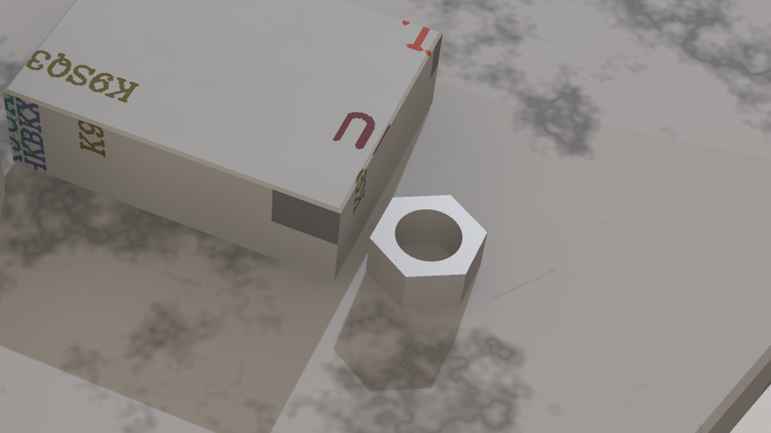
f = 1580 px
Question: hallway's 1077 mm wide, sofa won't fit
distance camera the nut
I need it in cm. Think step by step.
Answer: Physical size ≈ 2.8 cm
Opposite edges: (368, 252), (483, 252)
Size in the image = 483 - 368 = 115 px
Depth = focal length * physical size / size in the image = 1580 * 2.8 / 115 = 38.5 cm
